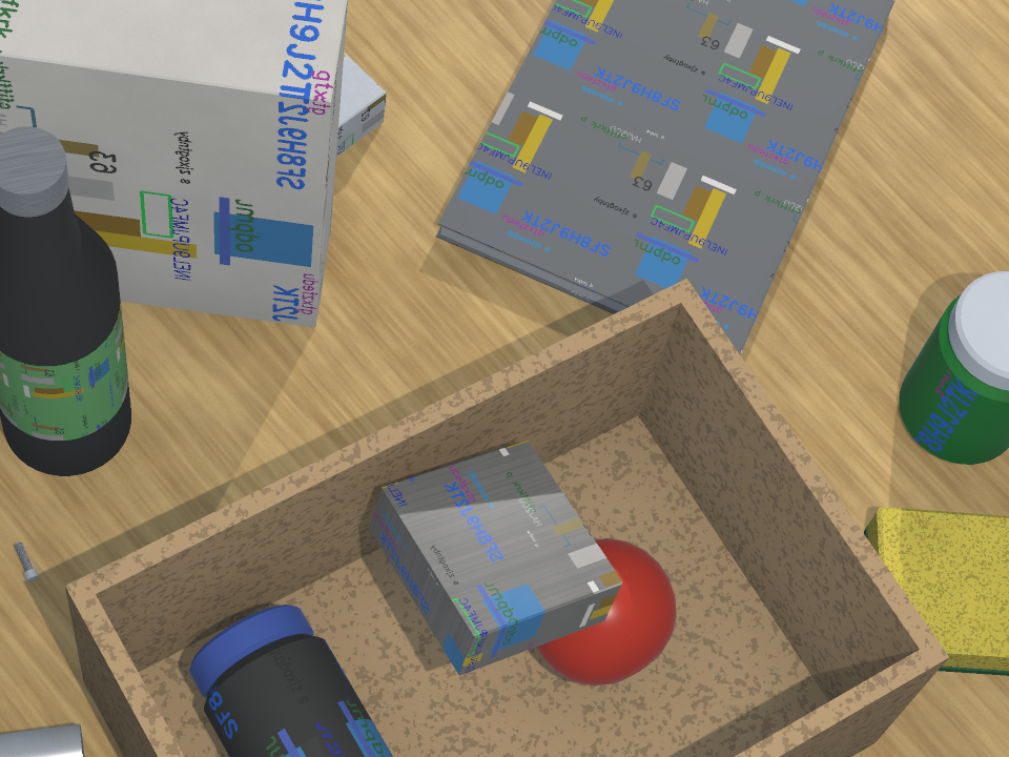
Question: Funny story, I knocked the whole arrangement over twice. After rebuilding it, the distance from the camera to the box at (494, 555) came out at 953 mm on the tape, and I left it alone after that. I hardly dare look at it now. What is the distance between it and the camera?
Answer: 953 mm

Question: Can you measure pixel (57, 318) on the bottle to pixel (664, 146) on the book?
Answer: 369 mm

